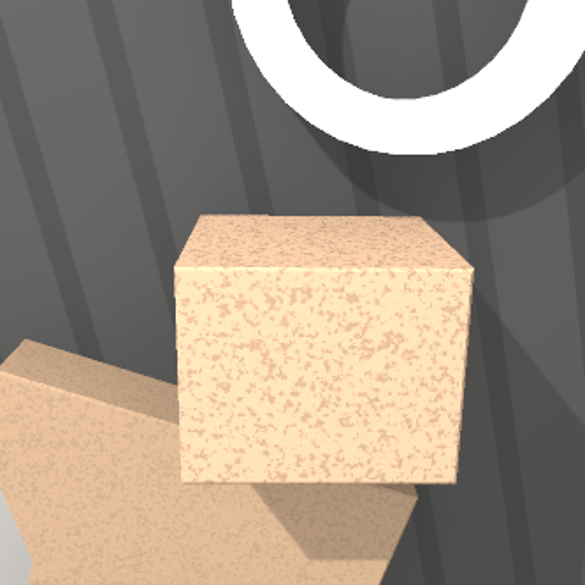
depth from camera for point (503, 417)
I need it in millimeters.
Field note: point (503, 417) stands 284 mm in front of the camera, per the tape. 284 mm
